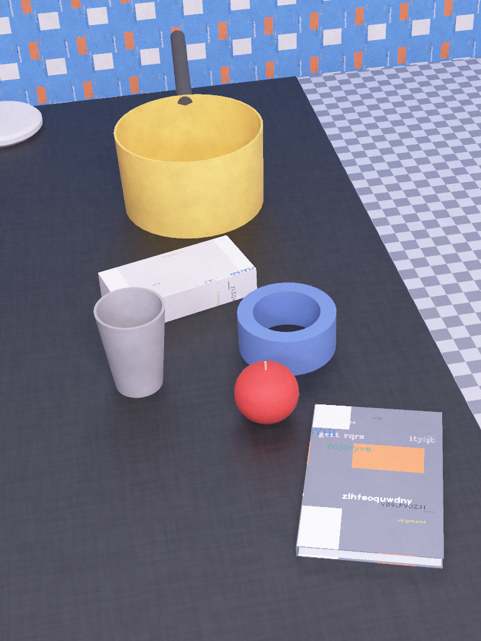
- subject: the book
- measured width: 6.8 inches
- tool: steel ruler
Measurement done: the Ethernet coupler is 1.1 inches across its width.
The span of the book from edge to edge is 6.8 inches.
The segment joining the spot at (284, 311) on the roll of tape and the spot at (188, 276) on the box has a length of 6.4 inches.
